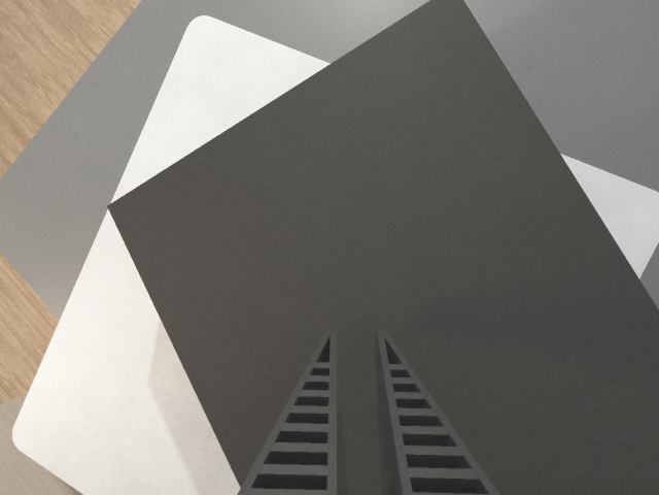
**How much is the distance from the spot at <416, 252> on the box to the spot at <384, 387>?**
5.9 cm.

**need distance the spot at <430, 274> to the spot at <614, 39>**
17.4 cm.

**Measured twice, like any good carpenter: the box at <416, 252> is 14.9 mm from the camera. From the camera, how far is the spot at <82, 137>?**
24.7 cm.

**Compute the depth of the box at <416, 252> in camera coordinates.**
Roughly 14.9 cm. The 14.9 mm figure must have the wrong number or unit.

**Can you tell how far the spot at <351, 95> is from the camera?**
15.5 cm.

